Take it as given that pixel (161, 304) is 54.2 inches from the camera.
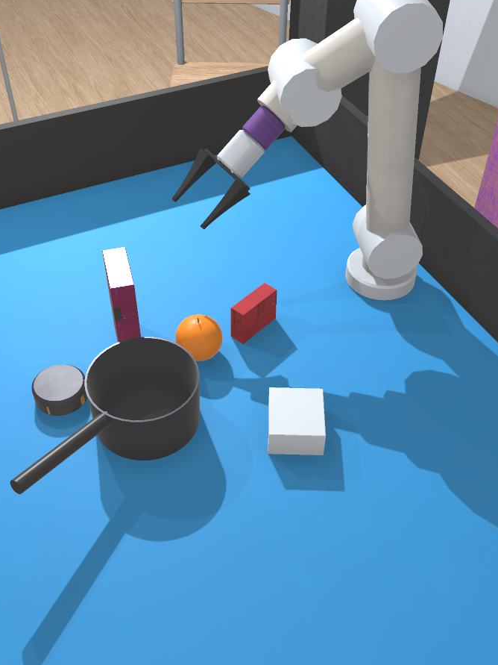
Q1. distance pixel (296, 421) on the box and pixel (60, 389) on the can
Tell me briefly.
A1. Straight line: 14.7 inches.

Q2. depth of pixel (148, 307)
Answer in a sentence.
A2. That's 53.9 inches.

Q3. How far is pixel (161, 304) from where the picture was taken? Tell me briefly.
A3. 54.2 inches, going by the figure you gave.

